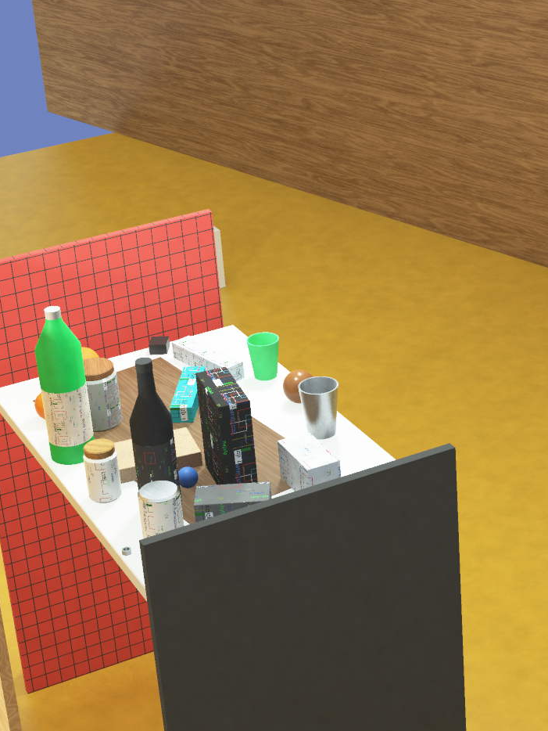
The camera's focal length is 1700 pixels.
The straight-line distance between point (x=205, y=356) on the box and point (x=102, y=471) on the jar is 0.56 meters.
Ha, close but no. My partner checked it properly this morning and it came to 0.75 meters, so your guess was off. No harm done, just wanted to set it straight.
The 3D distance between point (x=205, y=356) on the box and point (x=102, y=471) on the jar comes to 0.75 meters.
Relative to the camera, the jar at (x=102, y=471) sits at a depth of 4.21 meters.
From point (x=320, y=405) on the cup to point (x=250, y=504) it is 0.49 meters.
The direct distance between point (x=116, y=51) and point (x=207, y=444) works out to 6.55 meters.
